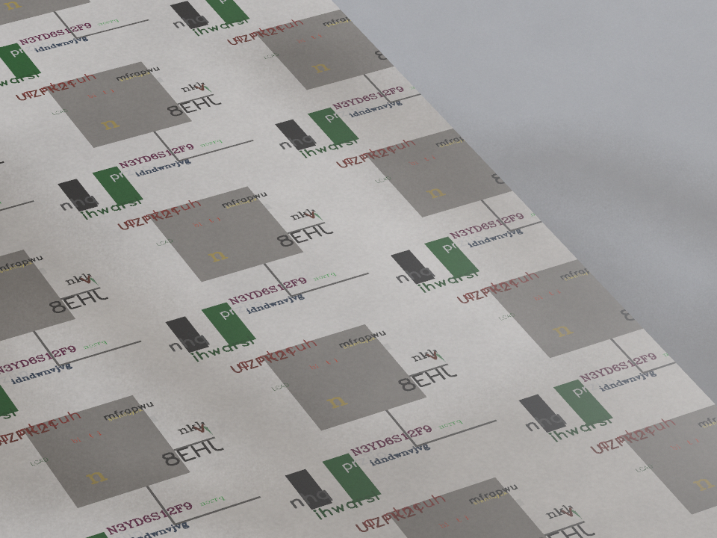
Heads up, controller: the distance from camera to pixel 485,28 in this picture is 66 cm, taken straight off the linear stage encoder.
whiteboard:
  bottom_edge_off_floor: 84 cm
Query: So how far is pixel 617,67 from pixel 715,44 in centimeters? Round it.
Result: 2
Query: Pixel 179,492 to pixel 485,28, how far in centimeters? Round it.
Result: 16
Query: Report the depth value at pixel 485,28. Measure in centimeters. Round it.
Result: 66
